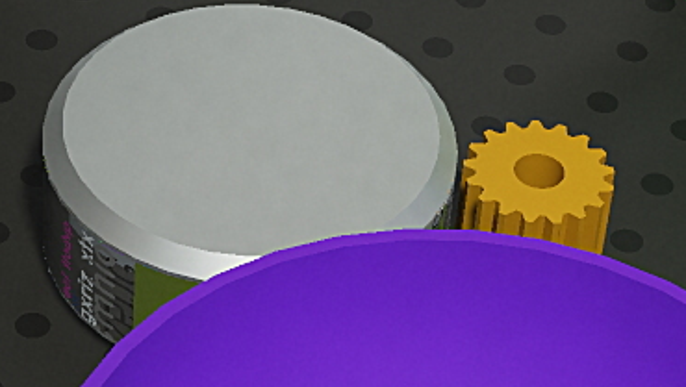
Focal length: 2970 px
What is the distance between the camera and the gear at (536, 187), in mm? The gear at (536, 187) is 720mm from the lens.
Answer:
720
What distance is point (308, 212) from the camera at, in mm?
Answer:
665
